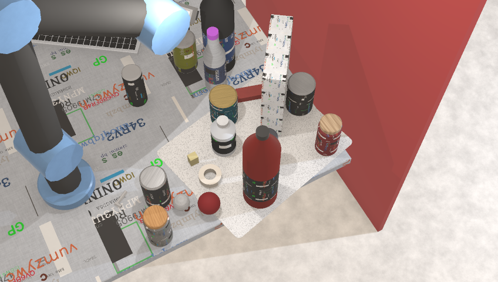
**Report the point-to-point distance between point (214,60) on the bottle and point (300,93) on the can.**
24 centimeters.

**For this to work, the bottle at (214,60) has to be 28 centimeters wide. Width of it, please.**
6 centimeters.

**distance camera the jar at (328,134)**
170 centimeters.

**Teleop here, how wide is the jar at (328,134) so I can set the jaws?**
6 centimeters.

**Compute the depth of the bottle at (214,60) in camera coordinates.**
177 centimeters.

